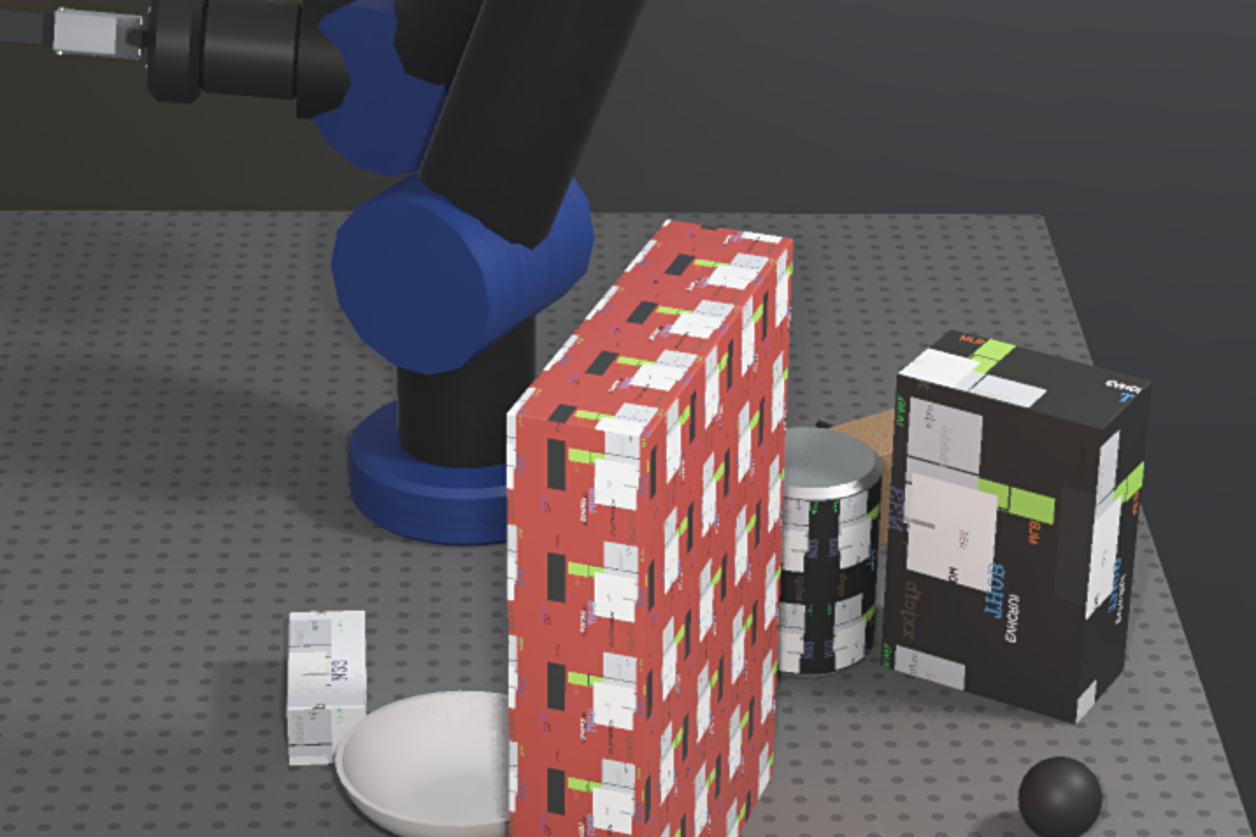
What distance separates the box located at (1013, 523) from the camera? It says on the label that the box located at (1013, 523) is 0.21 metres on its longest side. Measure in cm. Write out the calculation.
True span ≈ 21.0 cm (as stated)
Endpoints: (993, 698), (1027, 350)
Span in pixels = √((1027 - 993)² + (698 - 350)²) = 350 px
Focal length ≈ 3390 px
Distance from the camera = focal length · true span / span in pixels = 3390 · 21.0 / 350 = 203.4 cm
